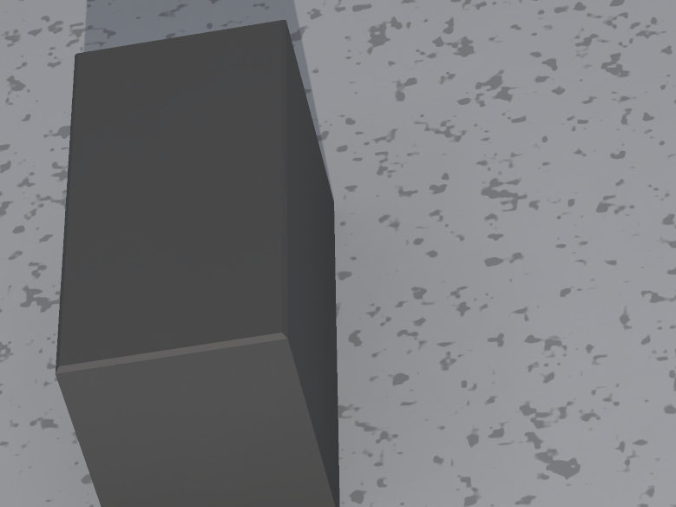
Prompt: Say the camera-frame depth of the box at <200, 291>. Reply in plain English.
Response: That's 62.2 cm.

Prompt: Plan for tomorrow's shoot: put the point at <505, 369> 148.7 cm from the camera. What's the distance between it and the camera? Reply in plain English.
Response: 66.1 cm from the camera.

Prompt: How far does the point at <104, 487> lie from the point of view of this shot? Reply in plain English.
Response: Approximately 63.3 cm.

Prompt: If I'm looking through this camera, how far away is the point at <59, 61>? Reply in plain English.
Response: About 75 cm.

